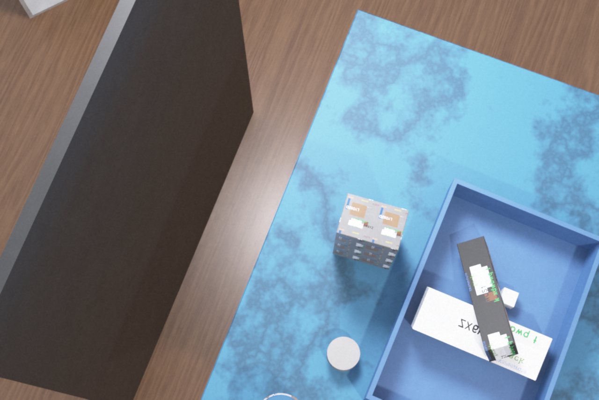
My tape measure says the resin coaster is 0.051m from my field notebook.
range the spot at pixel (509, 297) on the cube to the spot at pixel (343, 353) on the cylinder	0.3m.
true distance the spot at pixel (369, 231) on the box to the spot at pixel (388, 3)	1.3m.
